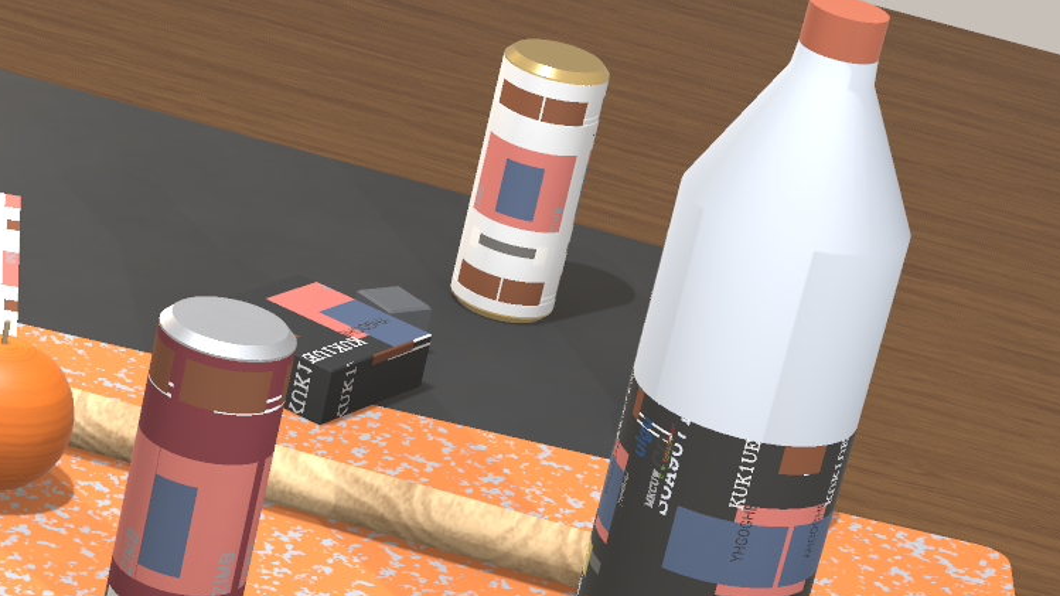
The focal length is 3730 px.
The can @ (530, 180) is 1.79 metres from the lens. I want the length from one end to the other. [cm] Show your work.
Distance from the camera ≈ 179.0 cm (given)
Edges: (498, 318), (561, 42)
Apparent size = √((561 - 498)² + (318 - 42)²) = 283 px
Real size = distance from the camera · apparent size / focal length = 179.0 · 283 / 3730 = 13.6 cm
